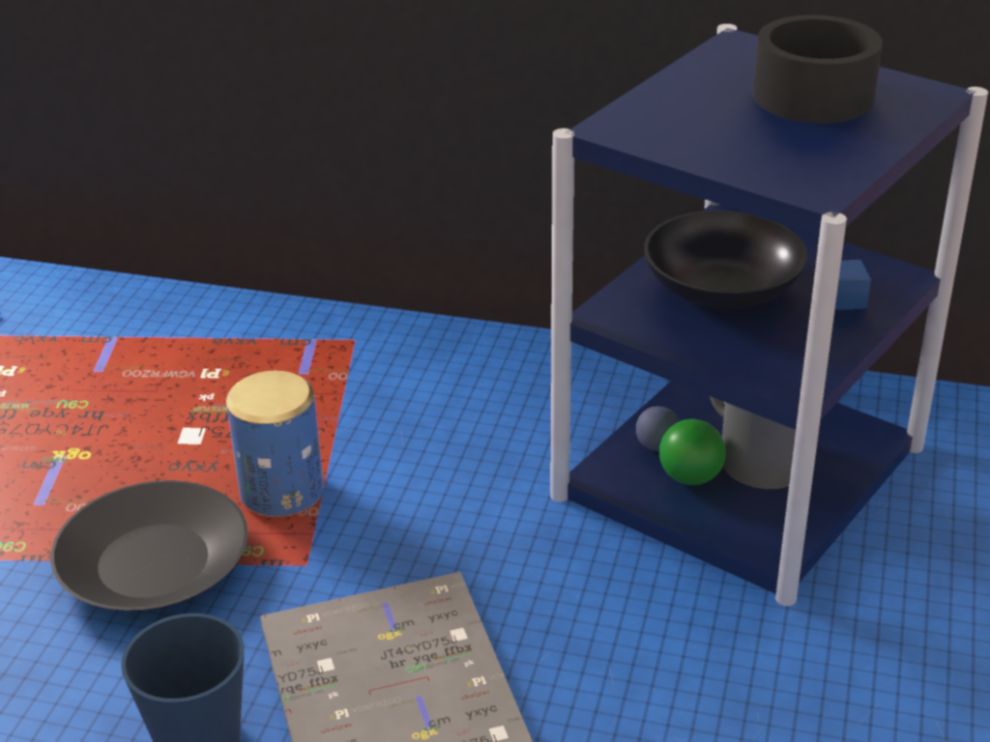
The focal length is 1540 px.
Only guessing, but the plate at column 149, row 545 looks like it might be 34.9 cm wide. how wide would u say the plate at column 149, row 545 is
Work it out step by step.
Distance from the camera ≈ 128.2 cm
Endpoints: (53, 569), (246, 520)
Apparent span = √((246 − 53)² + (569 − 520)²) = 199 px
Physical span = distance from the camera × apparent span / focal length = 128.2 × 199 / 1540 = 16.6 cm
